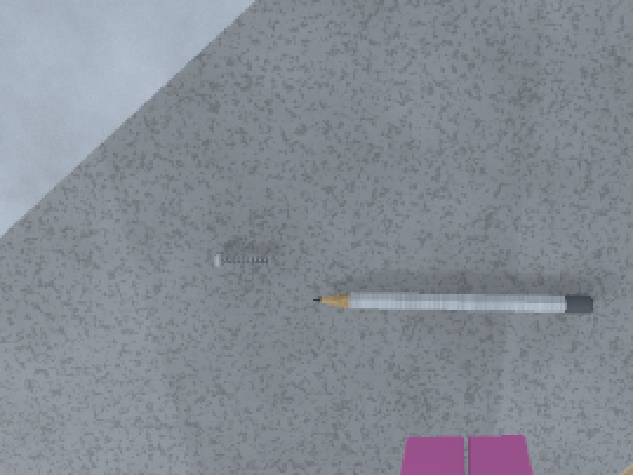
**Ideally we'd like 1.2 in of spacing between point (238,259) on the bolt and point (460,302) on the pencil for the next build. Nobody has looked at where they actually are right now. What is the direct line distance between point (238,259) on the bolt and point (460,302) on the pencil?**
3.8 in

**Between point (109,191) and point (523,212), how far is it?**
6.9 in

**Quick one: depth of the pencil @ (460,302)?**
13.9 in

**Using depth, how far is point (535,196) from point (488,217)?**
0.9 in

